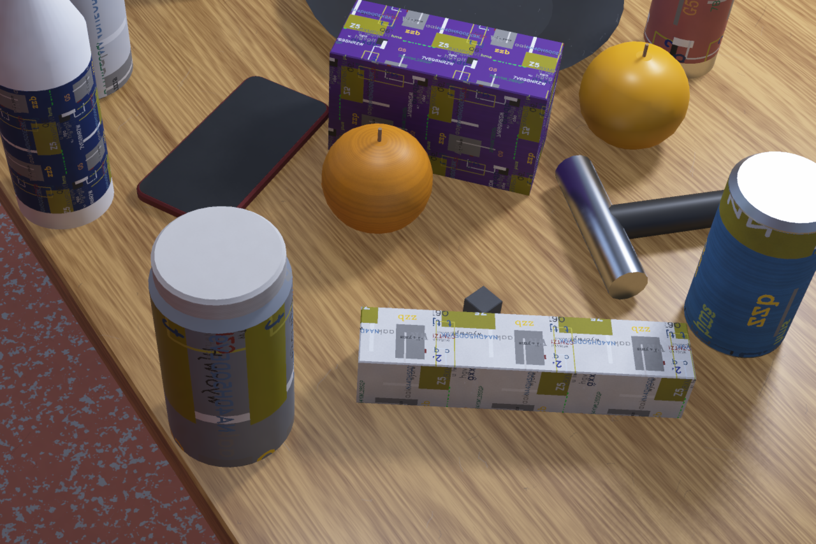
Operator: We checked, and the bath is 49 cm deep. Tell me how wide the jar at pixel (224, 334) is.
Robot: 7 cm.
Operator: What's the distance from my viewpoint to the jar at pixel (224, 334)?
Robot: 60.3 cm.
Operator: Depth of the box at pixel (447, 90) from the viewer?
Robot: 81 cm.
